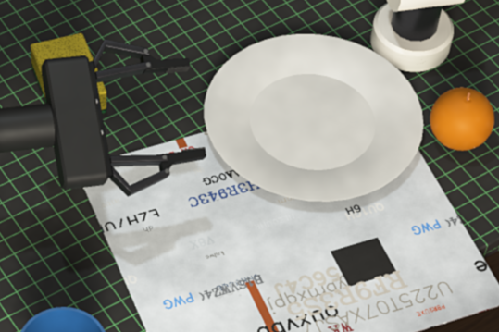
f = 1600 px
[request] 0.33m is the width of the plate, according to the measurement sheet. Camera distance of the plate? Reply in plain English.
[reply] That's 2.44m.
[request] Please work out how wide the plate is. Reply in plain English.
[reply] It's 0.33m, as stated.
